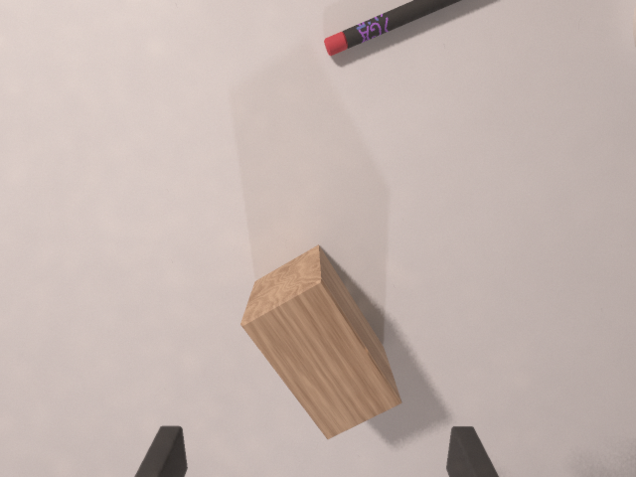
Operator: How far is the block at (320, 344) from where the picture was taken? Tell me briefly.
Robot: Depth: 226 mm.
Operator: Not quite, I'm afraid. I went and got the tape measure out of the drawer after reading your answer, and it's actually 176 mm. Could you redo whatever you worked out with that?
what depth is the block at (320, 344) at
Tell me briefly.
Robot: According to the information above, 176 mm.
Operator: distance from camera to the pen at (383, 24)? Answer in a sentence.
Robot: That's 175 mm.
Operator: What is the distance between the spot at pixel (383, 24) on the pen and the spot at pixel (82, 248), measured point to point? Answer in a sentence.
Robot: It comes to 199 mm.
